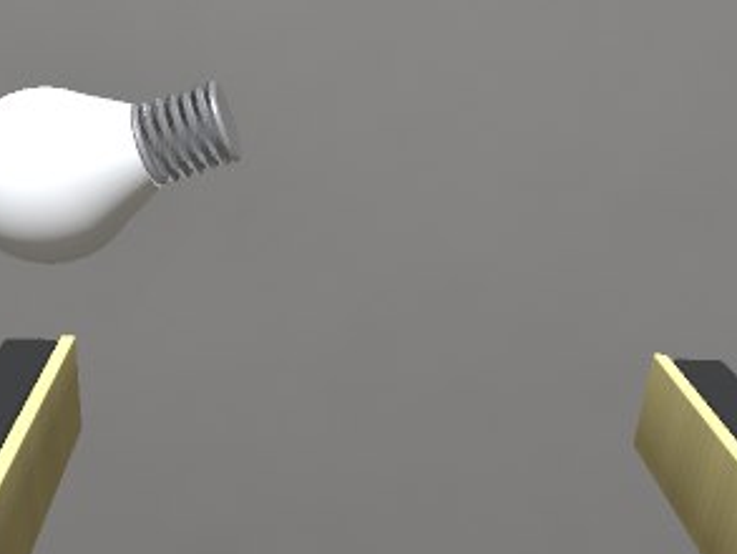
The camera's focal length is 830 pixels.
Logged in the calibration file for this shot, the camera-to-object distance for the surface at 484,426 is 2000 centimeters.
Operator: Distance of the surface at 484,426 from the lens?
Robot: Roughly 21.2 centimeters. The 2000 centimeters figure must have the wrong number or unit.
